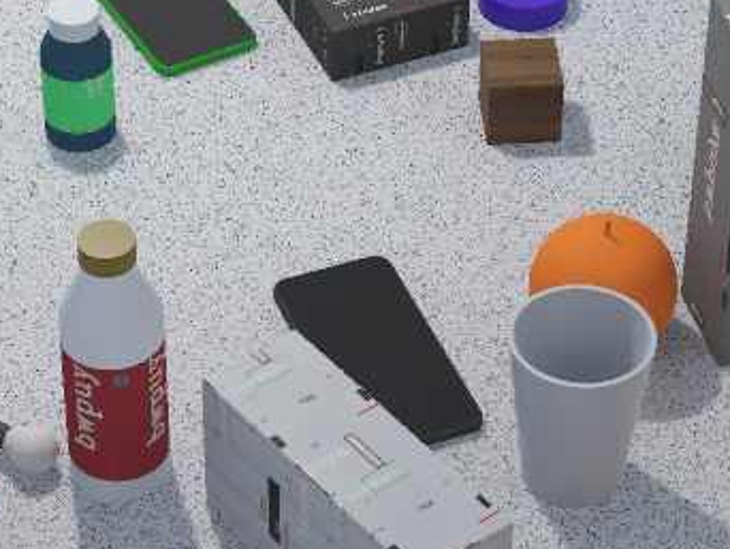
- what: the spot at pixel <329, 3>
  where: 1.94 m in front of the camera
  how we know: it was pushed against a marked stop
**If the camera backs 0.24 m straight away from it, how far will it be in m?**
2.18

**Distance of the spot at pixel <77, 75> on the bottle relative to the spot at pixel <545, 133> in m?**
0.28

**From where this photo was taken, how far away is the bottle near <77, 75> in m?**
1.85

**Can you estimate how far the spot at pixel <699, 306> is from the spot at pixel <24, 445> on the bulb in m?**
0.39

